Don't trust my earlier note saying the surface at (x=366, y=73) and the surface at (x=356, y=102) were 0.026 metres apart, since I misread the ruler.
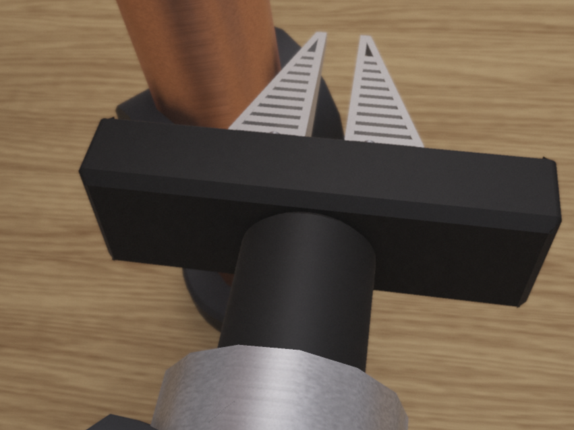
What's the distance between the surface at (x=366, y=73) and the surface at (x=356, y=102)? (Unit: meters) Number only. 0.02
